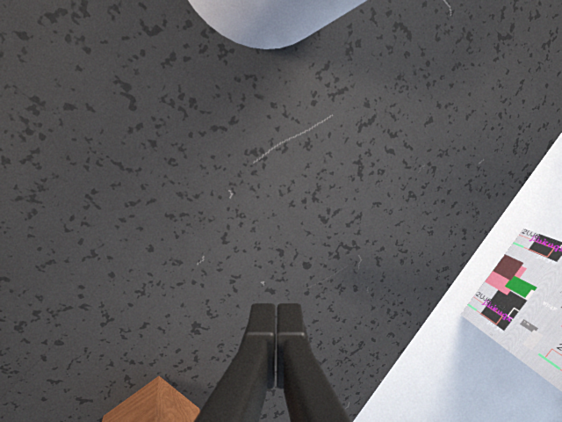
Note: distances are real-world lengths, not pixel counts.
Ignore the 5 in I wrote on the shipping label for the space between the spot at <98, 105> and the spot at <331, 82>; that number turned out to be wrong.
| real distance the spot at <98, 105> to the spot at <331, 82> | 4 in |
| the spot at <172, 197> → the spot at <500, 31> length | 8 in |
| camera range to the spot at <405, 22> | 6 in |
